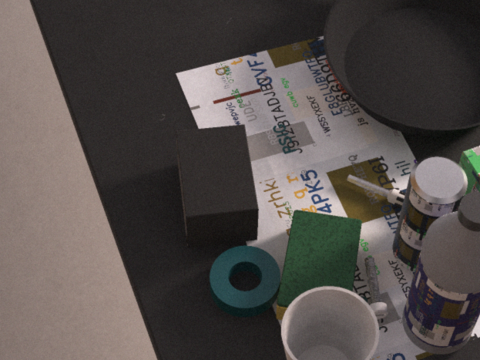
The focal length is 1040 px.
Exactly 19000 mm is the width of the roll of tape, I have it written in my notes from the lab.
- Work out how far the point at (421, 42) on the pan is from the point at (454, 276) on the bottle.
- roughly 412 mm
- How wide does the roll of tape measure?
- I think there's been a mix-up: it looks like 66 mm, not 19000 mm.
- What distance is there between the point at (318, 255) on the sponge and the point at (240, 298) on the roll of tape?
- roughly 84 mm
